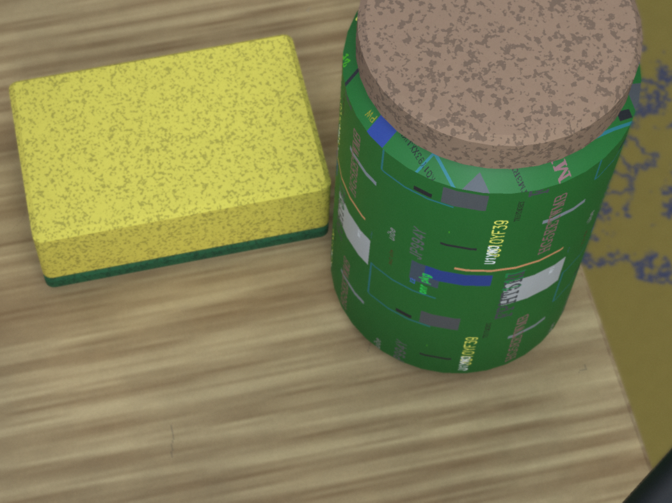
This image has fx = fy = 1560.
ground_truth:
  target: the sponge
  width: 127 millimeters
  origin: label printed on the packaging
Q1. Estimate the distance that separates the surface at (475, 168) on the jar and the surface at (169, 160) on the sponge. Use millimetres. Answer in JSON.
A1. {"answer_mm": 180}

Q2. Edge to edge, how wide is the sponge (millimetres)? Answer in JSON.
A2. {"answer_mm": 127}

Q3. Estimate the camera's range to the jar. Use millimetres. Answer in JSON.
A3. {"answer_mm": 523}

